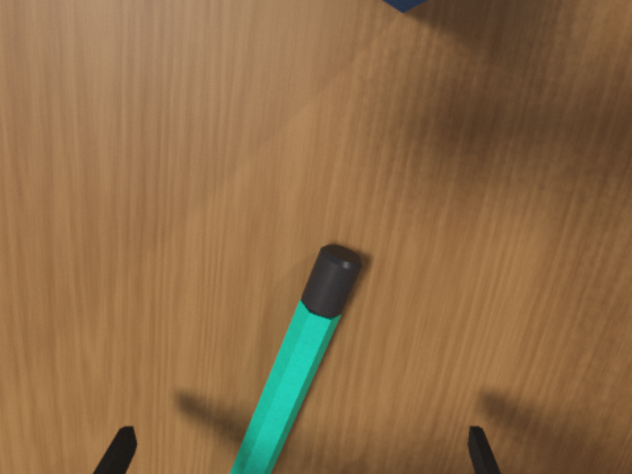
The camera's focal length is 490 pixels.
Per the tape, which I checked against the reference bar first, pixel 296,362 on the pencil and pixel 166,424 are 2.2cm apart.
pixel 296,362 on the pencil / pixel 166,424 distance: 2.2cm.
